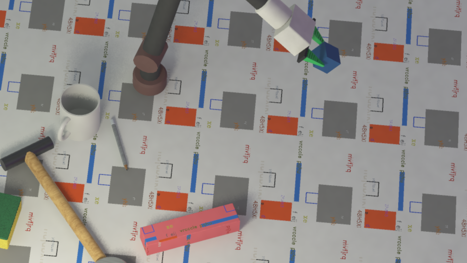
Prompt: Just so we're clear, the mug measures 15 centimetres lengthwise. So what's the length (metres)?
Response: 0.15

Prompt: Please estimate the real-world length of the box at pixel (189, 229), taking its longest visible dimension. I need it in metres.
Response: 0.26

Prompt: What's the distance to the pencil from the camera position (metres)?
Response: 7.4

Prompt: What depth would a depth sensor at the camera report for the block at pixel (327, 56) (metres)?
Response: 7.11

